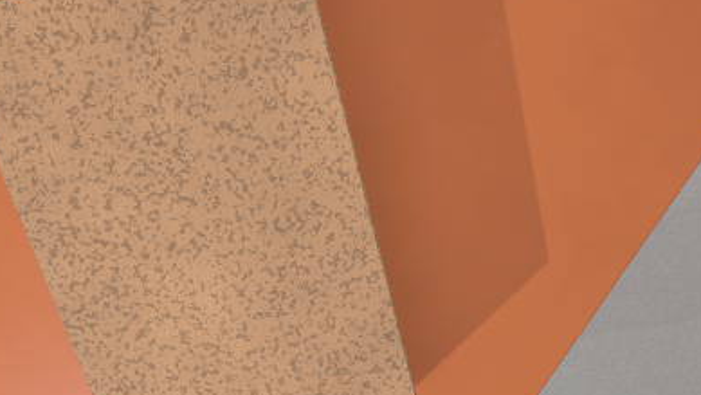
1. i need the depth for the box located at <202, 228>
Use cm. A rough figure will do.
19 cm.
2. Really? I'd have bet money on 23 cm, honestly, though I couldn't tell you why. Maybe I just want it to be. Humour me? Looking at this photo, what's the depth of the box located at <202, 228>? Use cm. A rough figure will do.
19 cm.
